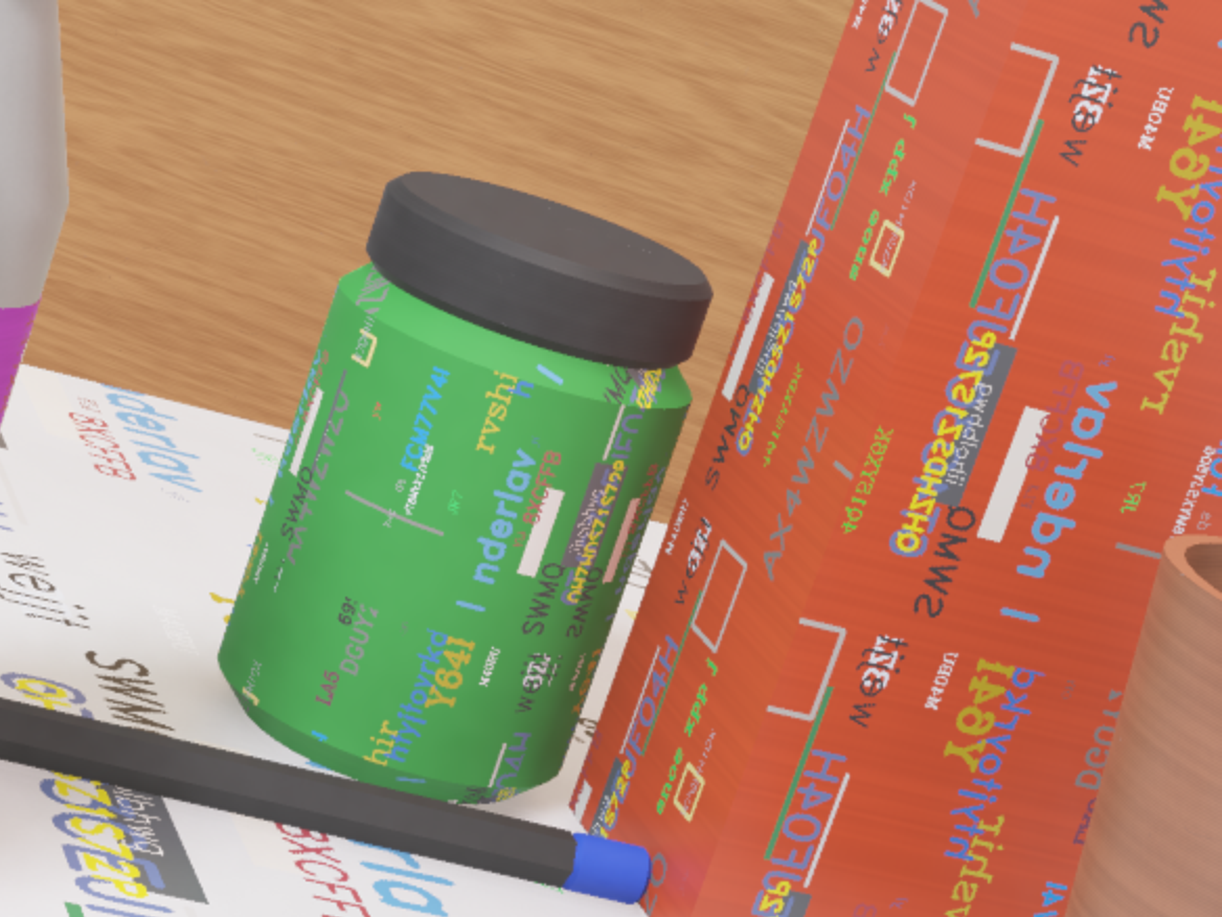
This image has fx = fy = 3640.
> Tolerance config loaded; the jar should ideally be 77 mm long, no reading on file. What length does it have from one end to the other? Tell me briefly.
105 mm.
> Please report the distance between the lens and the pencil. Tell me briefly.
Looks like 572 mm.
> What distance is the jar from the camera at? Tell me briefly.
The jar sits about 590 mm away.
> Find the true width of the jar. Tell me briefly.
I'd put it at 61 mm.
